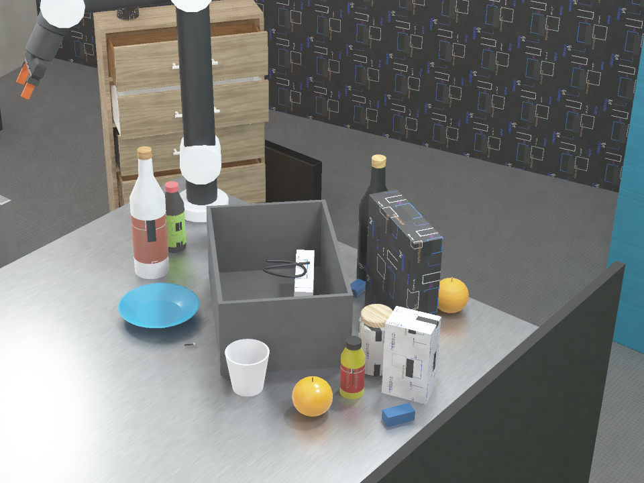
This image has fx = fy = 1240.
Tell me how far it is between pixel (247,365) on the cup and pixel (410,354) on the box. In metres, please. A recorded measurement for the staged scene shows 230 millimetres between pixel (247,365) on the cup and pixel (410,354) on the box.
0.23

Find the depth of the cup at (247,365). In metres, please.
1.74

